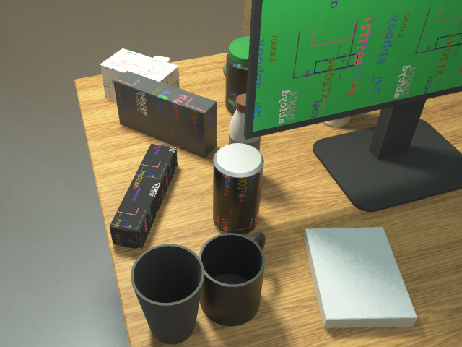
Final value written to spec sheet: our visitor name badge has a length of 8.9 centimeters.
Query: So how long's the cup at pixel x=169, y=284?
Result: 11.2 centimeters.
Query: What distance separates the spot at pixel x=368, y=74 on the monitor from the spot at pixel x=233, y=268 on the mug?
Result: 31.1 centimeters.
